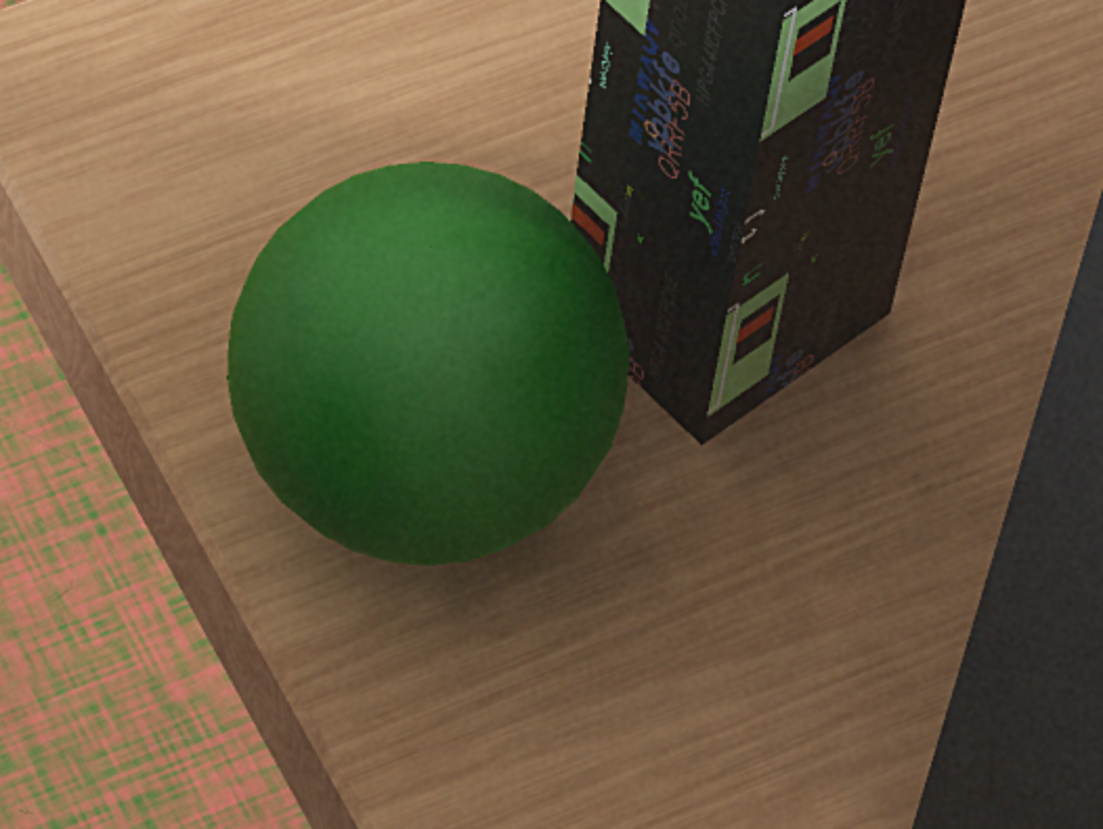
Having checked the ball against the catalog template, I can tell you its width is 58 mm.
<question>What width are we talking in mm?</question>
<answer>58 mm</answer>
